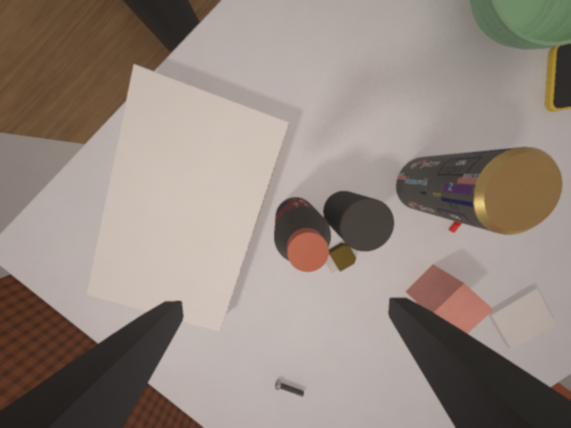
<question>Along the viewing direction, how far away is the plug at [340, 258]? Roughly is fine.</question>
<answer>28 centimetres</answer>
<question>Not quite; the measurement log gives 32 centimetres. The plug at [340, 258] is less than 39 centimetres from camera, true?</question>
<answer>yes</answer>
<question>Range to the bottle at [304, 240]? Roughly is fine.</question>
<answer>18 centimetres</answer>
